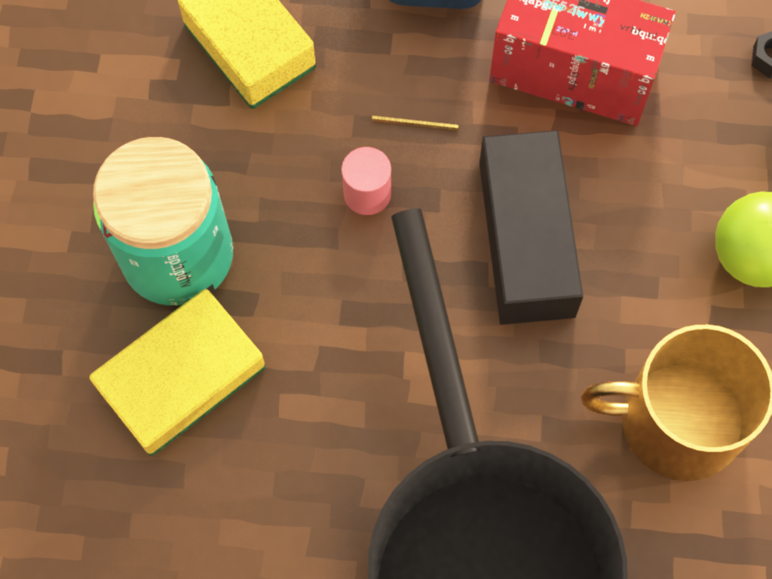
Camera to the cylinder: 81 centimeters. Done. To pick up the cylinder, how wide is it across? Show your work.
Distance from the camera = 81.0 cm (your figure)
Edge pixels: (342, 180), (390, 180)
Span in pixels = 390 − 342 = 48 px
Focal length ≈ 1390 px
True span = distance from the camera × span in pixels / focal length = 81.0 × 48 / 1390 = 2.8 cm
